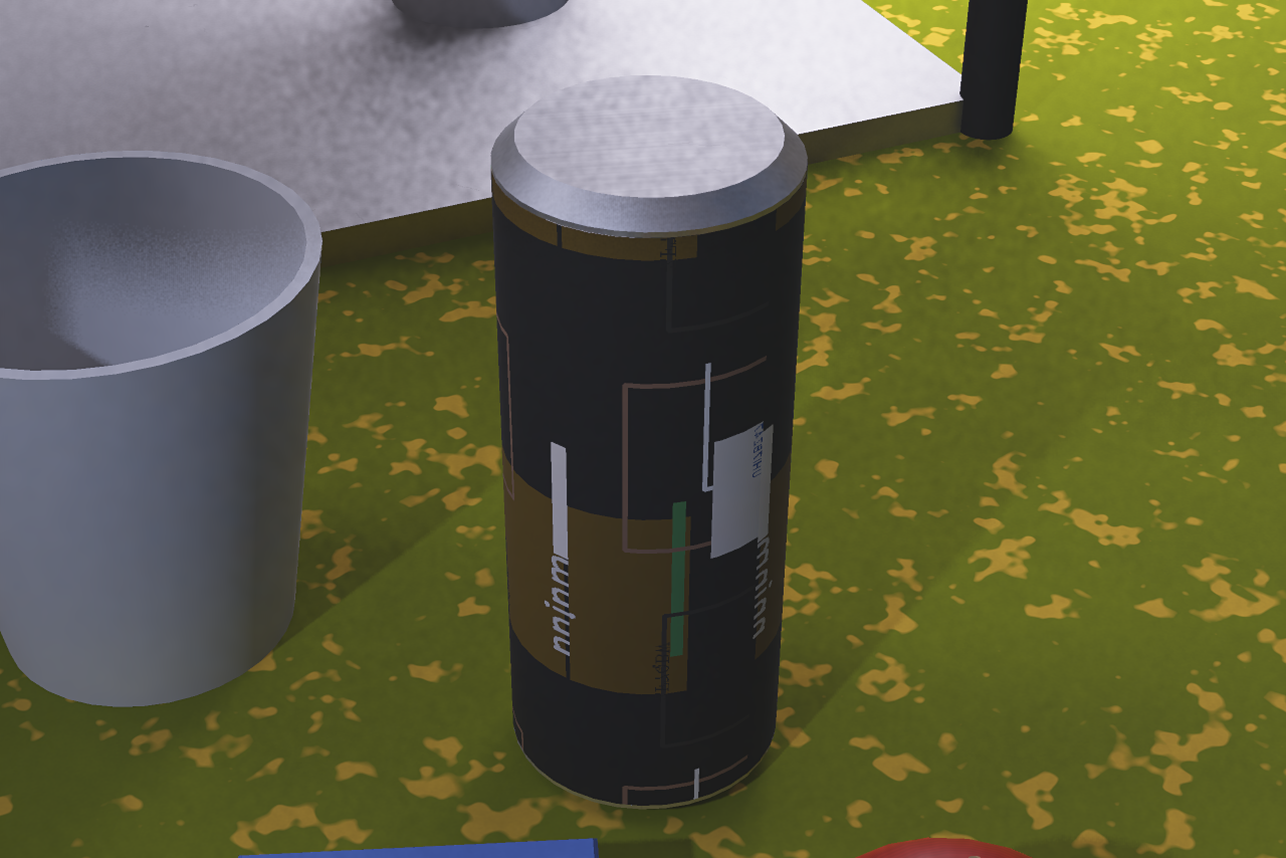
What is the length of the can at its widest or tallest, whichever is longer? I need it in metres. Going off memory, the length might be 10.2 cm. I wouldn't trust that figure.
0.138 m
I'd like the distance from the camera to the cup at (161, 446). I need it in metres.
0.381 m
